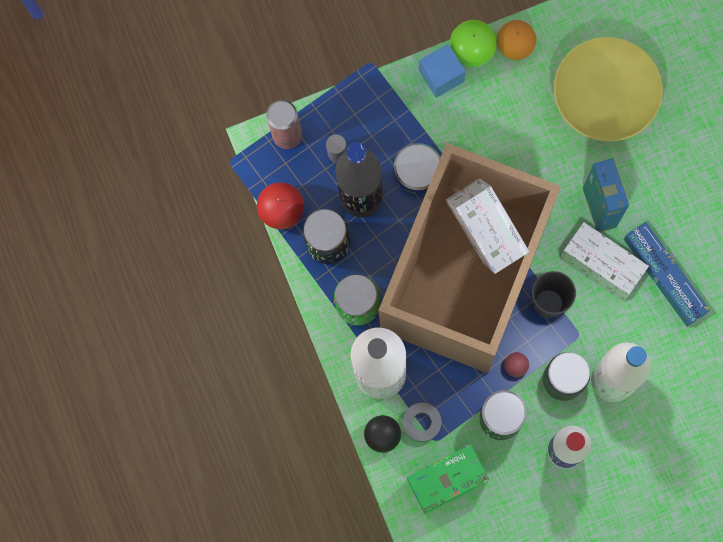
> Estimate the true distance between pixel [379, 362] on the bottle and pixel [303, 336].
about 1.21 m
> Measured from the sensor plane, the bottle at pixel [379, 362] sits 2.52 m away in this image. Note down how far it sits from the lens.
2.52 m
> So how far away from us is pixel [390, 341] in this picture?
about 2.54 m
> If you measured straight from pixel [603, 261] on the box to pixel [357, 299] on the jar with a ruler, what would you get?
about 0.43 m
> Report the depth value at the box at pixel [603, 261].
about 2.75 m
